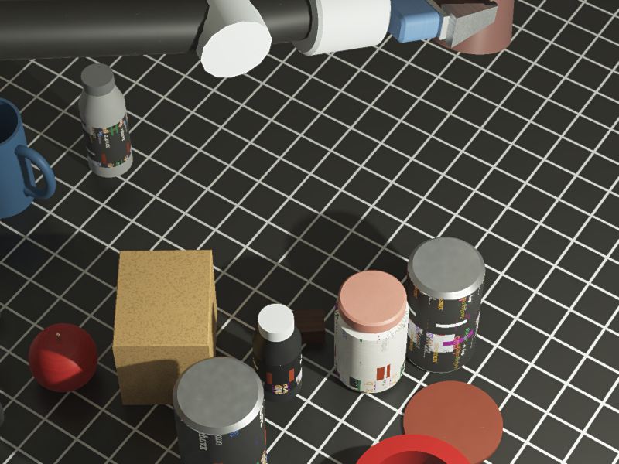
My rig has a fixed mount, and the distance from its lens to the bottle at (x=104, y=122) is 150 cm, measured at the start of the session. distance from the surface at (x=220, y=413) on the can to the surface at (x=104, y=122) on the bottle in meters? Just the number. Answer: 0.35
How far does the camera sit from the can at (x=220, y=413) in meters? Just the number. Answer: 1.28
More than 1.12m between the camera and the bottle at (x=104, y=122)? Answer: Yes
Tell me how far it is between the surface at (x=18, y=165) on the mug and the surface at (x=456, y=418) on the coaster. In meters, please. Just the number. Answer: 0.46
